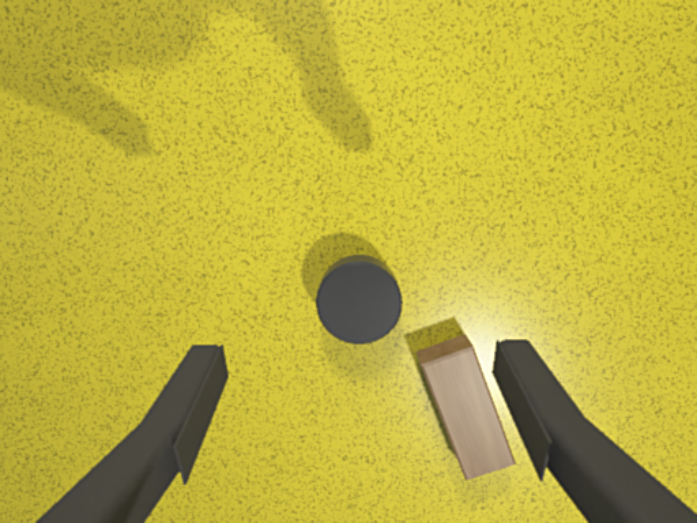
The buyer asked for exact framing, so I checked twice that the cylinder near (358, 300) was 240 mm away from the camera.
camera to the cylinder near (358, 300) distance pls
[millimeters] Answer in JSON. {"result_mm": 240}
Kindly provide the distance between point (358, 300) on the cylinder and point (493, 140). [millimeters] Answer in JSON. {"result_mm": 119}
